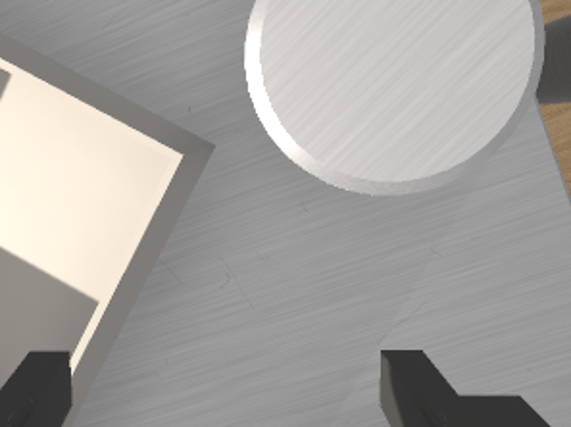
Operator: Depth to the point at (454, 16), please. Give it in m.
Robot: 0.14
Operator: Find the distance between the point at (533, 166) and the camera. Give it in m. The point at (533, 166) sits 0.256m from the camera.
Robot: 0.256
